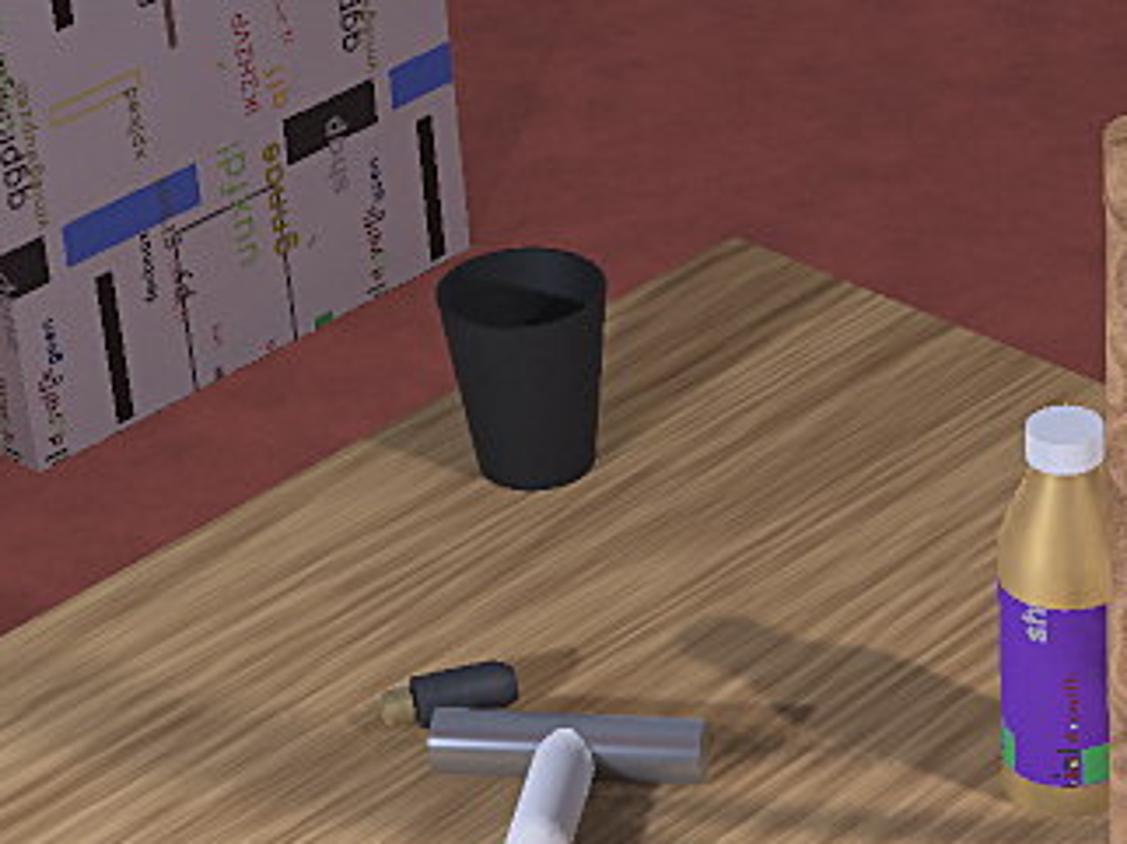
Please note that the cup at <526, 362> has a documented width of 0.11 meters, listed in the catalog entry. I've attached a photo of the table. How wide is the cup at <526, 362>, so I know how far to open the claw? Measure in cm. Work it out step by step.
True size ≈ 11.0 cm (your figure)
Answer: 11.0 cm
